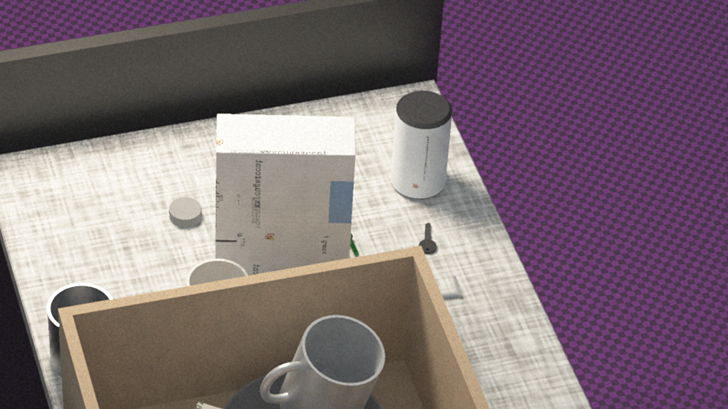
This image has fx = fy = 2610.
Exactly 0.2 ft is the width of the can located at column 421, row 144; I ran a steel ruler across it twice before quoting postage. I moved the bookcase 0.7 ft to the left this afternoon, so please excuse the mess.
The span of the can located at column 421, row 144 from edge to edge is 0.2 ft.
